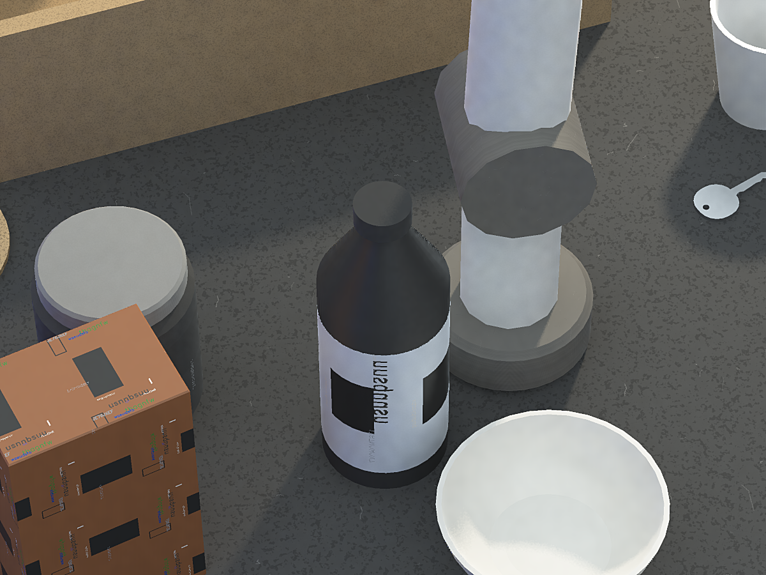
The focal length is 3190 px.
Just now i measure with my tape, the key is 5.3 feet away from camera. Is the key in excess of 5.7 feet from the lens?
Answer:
no
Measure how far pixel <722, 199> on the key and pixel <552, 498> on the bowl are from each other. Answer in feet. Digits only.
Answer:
0.7
